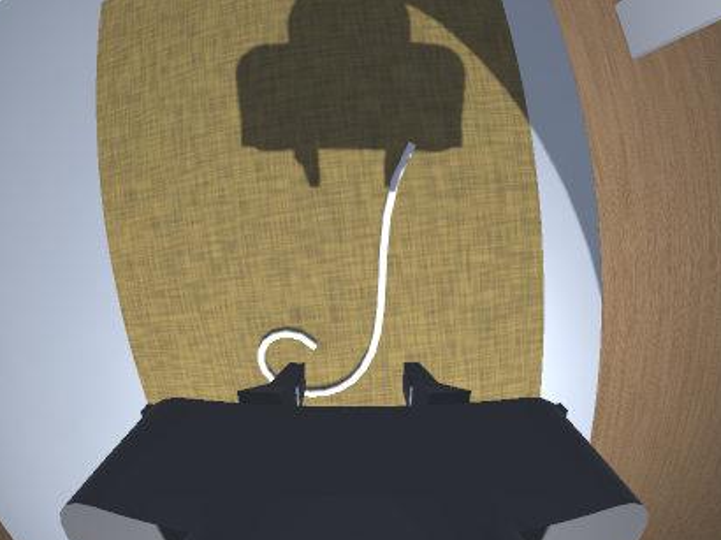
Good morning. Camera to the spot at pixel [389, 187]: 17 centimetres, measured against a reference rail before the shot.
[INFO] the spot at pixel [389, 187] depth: 17 centimetres.
